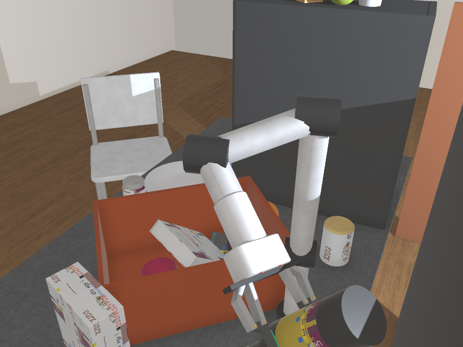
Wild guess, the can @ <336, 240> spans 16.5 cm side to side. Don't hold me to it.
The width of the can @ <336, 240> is 7.2 cm.
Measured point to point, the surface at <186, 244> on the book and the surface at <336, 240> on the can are 37.3 cm apart.
